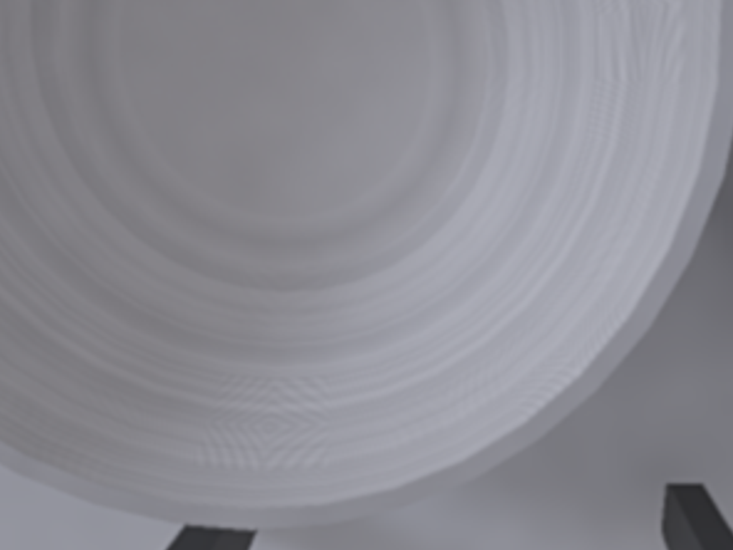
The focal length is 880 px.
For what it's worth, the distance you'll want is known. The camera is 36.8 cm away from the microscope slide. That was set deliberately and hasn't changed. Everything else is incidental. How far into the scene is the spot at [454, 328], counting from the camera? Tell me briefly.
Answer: Depth: 13.2 cm.
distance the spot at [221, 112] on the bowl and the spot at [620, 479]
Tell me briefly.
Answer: Straight line: 9.2 cm.
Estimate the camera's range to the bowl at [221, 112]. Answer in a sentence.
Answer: Its depth is about 13.9 cm.
